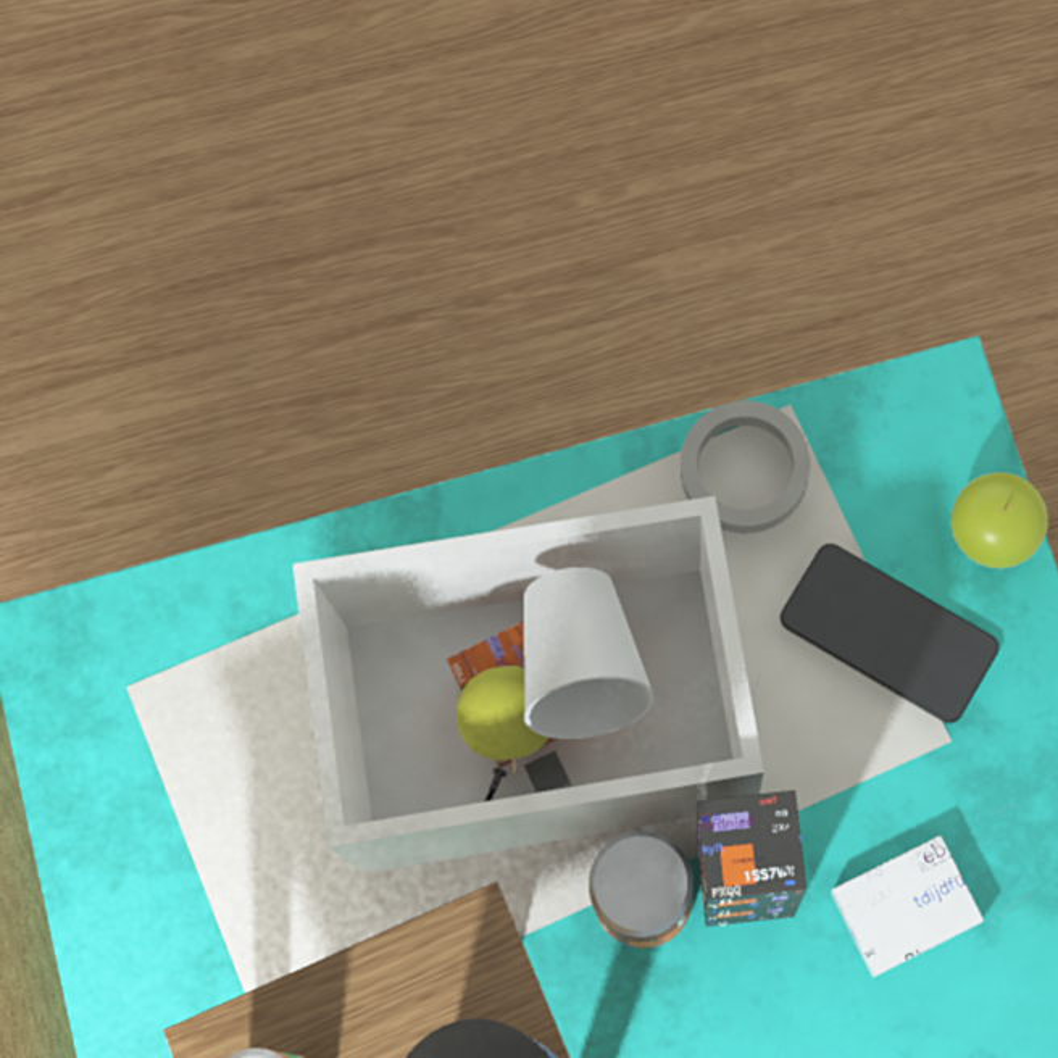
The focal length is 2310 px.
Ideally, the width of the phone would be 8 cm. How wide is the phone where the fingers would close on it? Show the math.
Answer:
Depth ≈ 178.4 cm
Edge pixels: (865, 674), (914, 590)
Size in pixels = √((914 - 865)² + (674 - 590)²) = 97 px
Physical size = depth × size in pixels / focal length = 178.4 × 97 / 2310 = 7.5 cm
